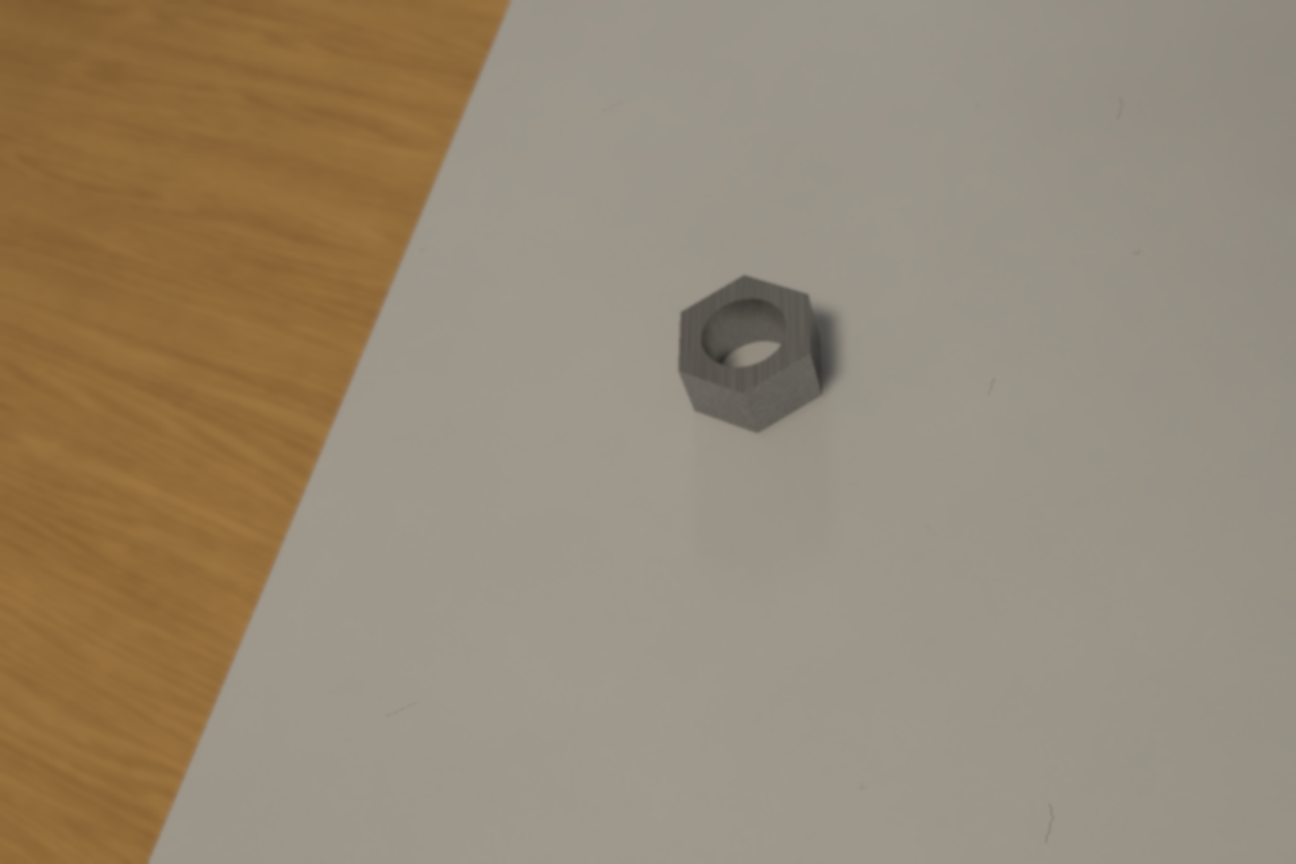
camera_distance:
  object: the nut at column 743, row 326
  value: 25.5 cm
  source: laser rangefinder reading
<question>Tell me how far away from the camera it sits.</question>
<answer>25.5 cm</answer>
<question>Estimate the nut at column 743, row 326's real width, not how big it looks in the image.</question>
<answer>2.3 cm</answer>
